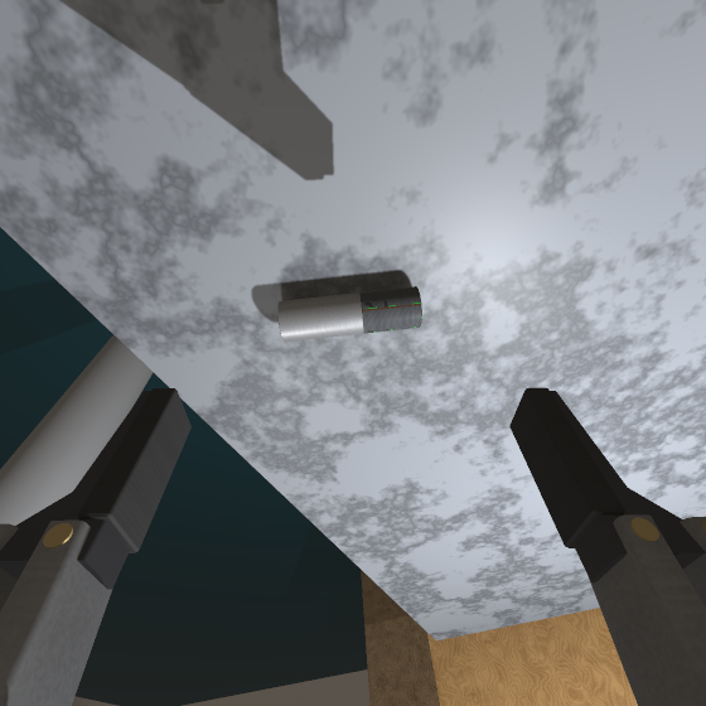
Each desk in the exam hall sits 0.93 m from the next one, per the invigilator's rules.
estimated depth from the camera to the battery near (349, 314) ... 0.18 m
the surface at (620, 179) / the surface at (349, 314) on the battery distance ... 0.14 m
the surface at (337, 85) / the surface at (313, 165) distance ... 0.03 m
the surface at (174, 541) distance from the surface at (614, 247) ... 2.23 m
